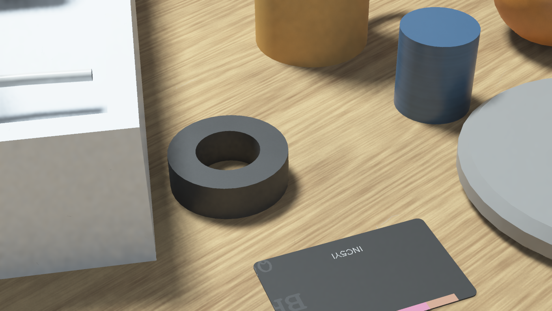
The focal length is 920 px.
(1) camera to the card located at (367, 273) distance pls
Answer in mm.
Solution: 408 mm
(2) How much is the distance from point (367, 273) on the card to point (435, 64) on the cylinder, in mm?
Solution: 128 mm
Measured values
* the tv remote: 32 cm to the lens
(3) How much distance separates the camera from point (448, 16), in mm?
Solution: 494 mm
